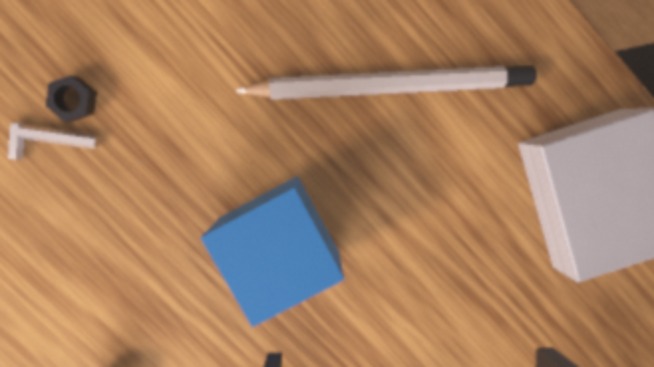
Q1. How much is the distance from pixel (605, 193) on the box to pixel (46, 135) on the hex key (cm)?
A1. ~26.5 cm

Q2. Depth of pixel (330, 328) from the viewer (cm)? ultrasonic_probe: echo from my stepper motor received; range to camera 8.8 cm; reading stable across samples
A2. ~27.4 cm

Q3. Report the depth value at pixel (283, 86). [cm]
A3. ~24.8 cm

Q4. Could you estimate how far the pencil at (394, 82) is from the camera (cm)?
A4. ~24.9 cm

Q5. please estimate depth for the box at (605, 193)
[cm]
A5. ~24.1 cm

